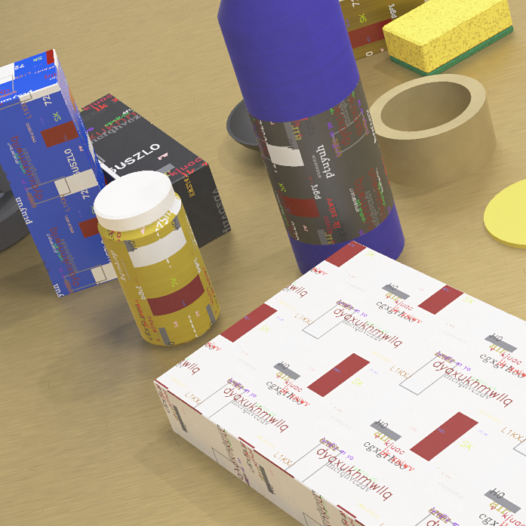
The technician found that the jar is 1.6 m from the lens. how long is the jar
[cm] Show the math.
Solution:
Distance from the camera = 160.0 cm (given)
Edges: (124, 175), (187, 342)
Apparent size = sqrt((187 - 124)^2 + (342 - 175)^2) = 178 px
Focal length ≈ 1540 px
True size = distance from the camera * apparent size / focal length = 160.0 * 178 / 1540 = 18.5 cm
